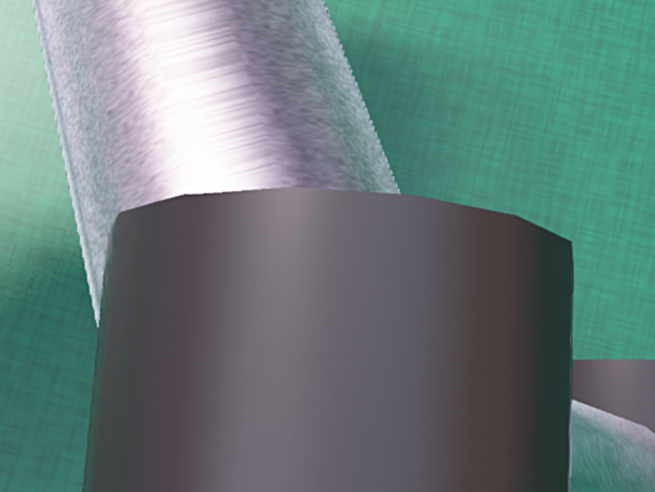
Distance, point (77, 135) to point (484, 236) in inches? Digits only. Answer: 3.3
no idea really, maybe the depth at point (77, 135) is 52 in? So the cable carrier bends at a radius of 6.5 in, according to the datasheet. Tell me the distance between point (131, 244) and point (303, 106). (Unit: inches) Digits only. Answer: 1.7
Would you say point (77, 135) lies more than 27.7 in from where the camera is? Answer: No
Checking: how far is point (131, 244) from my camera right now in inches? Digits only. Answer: 7.8
